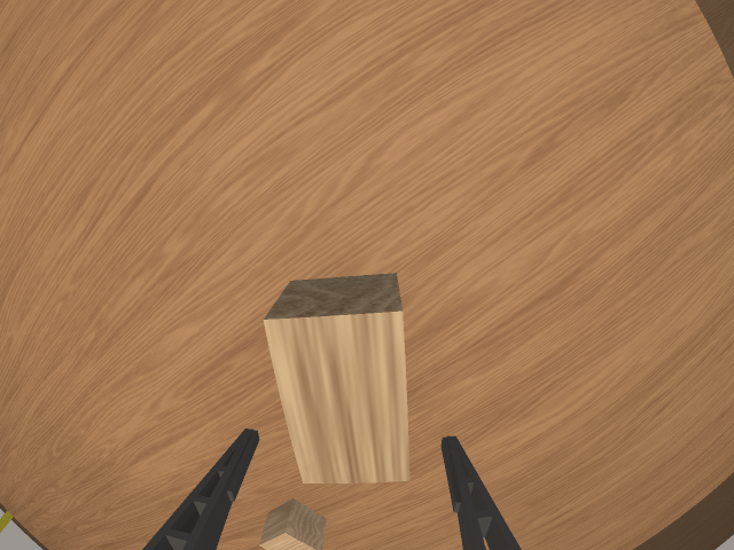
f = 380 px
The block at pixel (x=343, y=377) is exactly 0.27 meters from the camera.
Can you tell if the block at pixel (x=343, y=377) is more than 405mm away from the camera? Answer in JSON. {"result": false}
